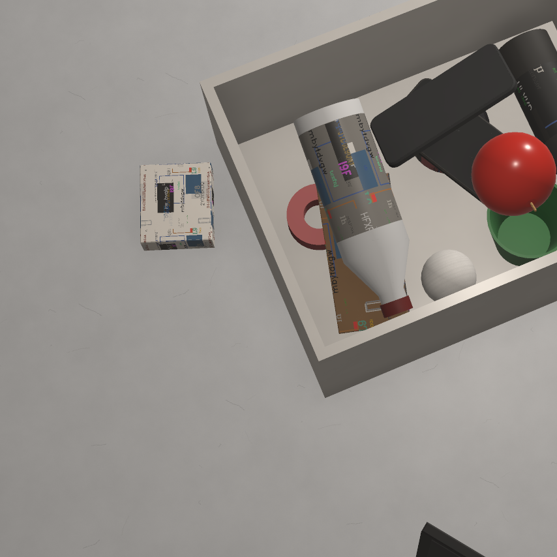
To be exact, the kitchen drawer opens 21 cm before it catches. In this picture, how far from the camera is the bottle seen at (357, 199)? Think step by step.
True span ~ 6.7 cm
Edge pixels: (328, 221), (394, 198)
Span in pixels = sqrt((394 - 328)**2 + (221 - 198)**2) = 70 px
Focal length ~ 1580 px
Depth = focal length * true span / span in pixels = 1580 * 6.7 / 70 = 151.2 cm
